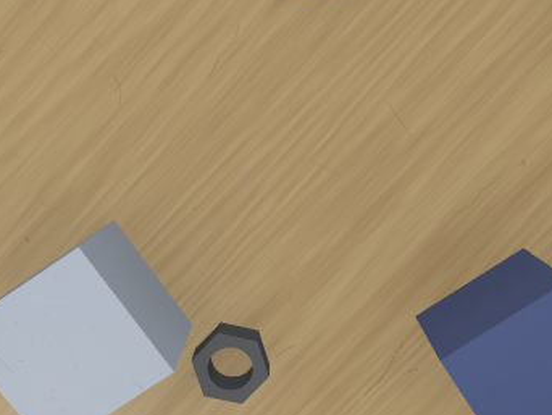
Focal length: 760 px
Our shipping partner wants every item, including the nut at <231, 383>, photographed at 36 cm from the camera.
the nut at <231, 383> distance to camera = 18 cm
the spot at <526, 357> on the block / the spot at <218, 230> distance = 7.5 cm
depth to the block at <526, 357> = 15 cm
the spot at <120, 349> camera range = 15.1 cm
